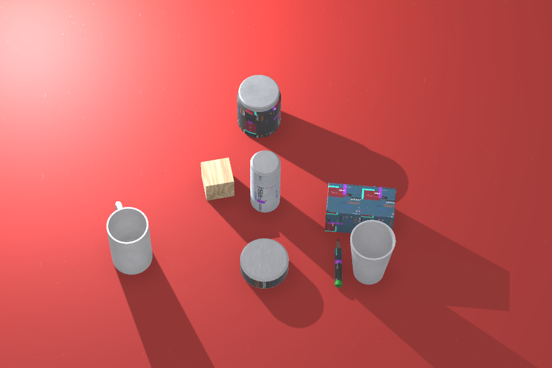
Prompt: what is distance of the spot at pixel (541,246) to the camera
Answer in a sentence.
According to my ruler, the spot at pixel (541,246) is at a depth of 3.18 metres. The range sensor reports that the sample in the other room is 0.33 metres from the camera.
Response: The camera sees the spot at pixel (541,246) at a depth of 3.18 metres.

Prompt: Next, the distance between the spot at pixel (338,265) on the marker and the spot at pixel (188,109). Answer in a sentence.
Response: Between the spot at pixel (338,265) on the marker and the spot at pixel (188,109), the distance is 0.52 metres.

